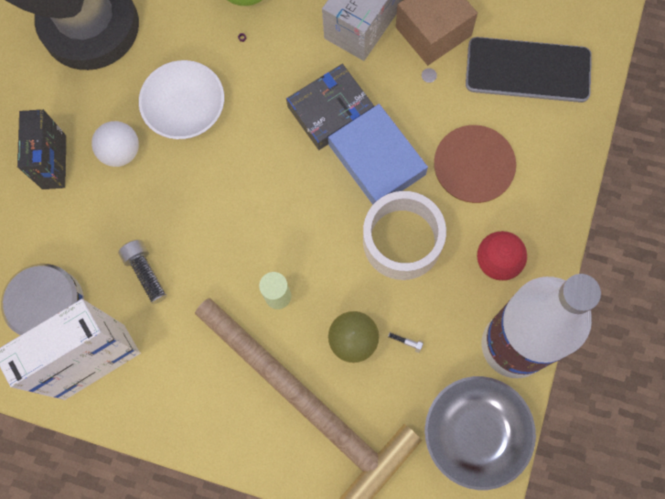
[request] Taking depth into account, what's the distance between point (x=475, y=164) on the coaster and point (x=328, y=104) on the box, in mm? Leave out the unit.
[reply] 190
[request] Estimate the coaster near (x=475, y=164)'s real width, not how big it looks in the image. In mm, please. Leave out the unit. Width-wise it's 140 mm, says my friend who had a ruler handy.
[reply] 140
